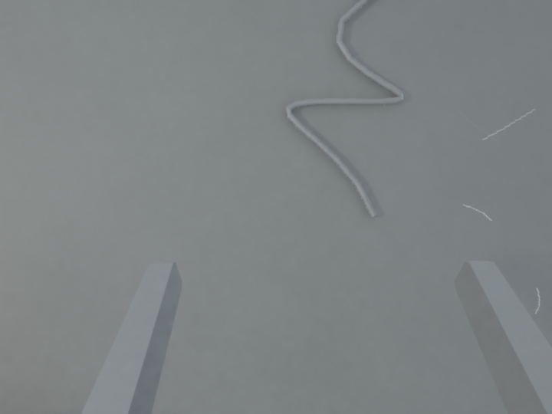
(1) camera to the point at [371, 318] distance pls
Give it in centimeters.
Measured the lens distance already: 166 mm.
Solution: 16.6
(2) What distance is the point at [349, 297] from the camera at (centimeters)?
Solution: 16.5
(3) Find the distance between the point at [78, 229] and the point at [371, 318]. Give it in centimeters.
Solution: 14.2
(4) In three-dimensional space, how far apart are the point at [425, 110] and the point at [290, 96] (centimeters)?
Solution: 7
